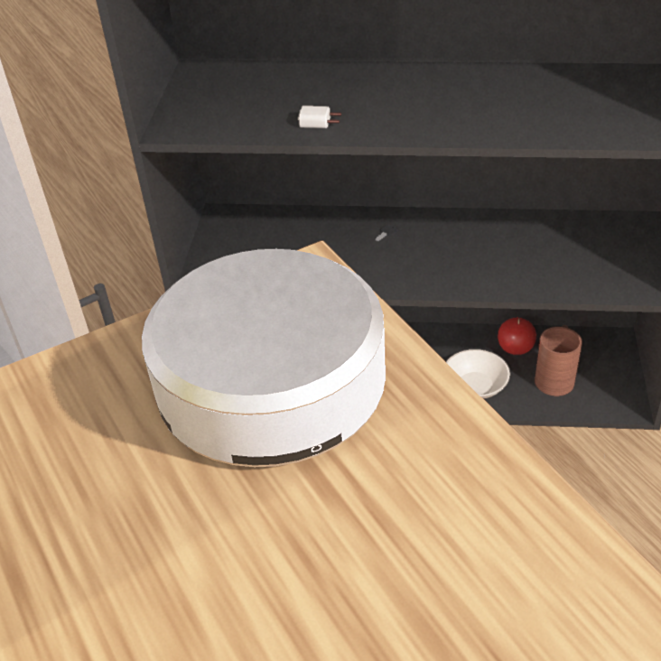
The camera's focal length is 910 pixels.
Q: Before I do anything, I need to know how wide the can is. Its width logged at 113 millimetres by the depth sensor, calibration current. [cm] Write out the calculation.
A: Physical span ≈ 11.3 cm (your figure)
No estimate is needed, so the answer is 11.3 cm.
